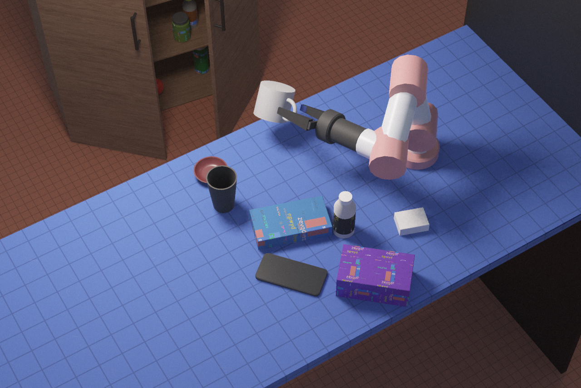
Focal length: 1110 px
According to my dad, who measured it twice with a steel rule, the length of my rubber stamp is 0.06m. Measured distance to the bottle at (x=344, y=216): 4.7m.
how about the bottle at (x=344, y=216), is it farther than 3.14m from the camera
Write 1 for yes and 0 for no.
1
